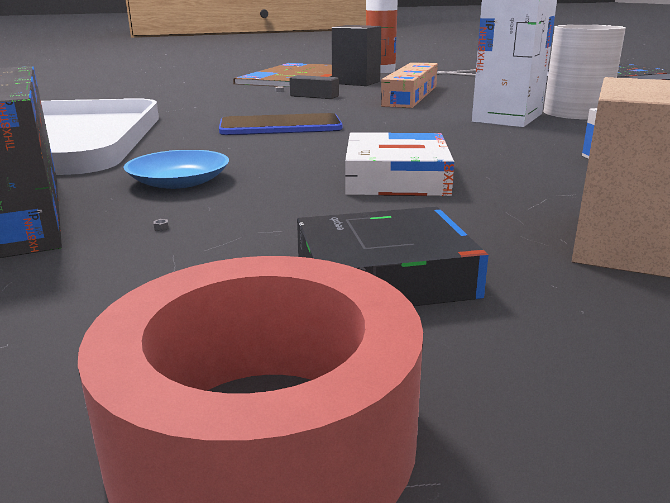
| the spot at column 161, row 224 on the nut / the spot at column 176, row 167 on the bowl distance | 0.142 m |
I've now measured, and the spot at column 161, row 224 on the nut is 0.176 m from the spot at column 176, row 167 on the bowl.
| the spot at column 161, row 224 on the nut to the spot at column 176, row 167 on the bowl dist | 0.176 m |
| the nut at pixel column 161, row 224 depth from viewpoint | 0.512 m |
